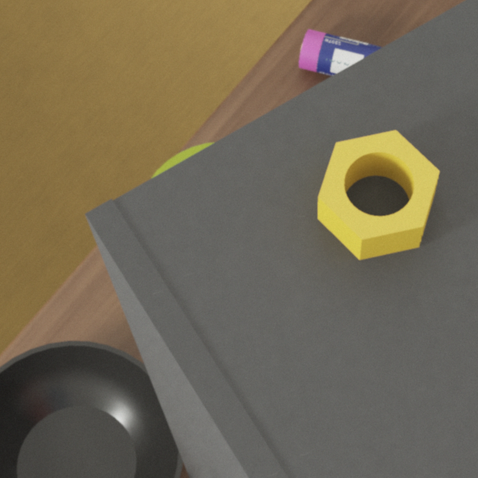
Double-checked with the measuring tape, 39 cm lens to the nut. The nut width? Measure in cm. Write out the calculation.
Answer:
Distance from the camera: about 39.0 cm (given)
Edge pixels: (324, 179), (429, 210)
Size in pixels = sqrt((429 - 324)^2 + (210 - 179)^2) = 109 px
Focal length: about 1340 px
True size = distance from the camera * size in pixels / focal length = 39.0 * 109 / 1340 = 3.2 cm
